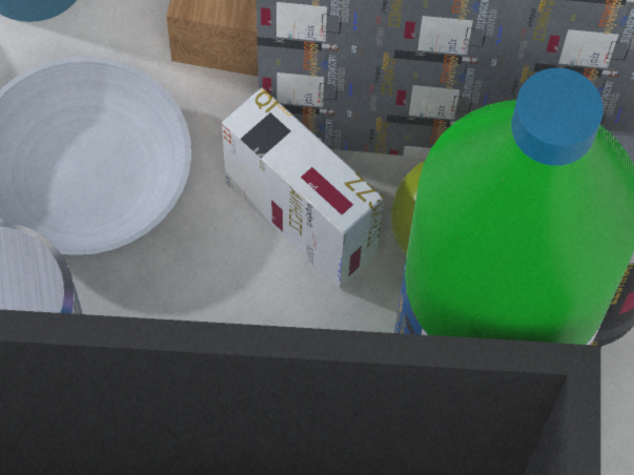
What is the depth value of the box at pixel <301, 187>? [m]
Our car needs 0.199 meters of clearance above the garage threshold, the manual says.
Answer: approximately 0.877 meters
